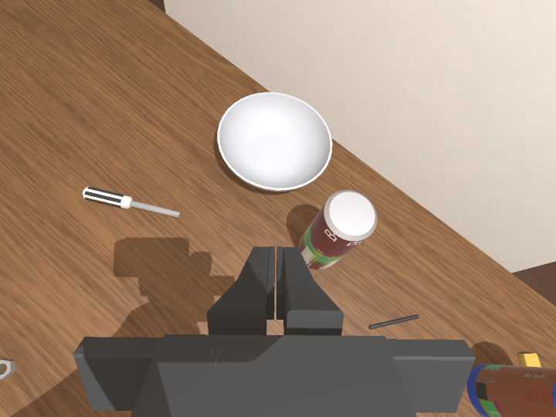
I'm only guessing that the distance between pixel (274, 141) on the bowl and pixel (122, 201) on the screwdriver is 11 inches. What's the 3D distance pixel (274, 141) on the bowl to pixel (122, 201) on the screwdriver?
8.7 inches
